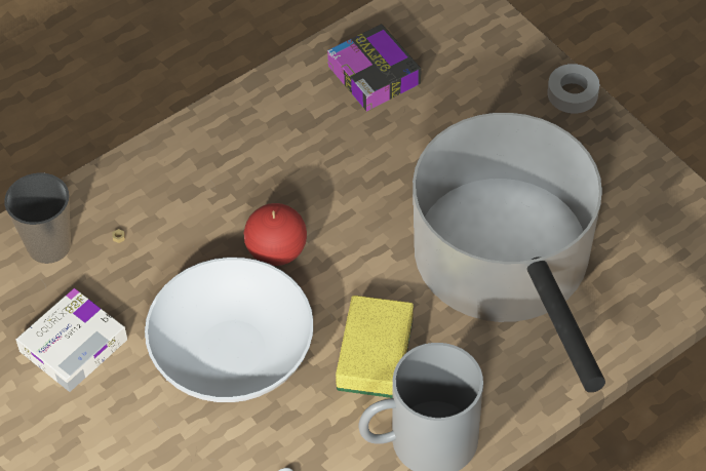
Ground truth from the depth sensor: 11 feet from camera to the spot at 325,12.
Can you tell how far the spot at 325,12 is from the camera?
11 feet
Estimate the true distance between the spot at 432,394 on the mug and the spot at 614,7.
4.8 feet
